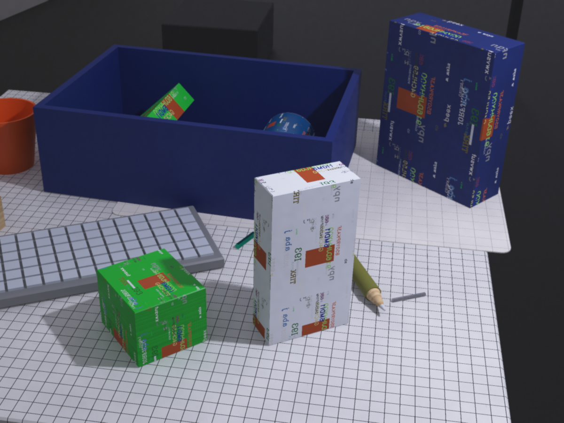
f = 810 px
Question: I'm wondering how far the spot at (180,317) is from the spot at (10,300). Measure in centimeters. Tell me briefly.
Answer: My estimate is 19.8 centimetres.

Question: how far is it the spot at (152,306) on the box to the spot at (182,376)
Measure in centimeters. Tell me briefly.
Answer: Approximately 7.4 centimetres.

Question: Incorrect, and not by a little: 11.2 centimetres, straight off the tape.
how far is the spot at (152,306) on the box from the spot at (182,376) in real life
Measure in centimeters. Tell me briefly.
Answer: It comes to 11.2 centimetres.

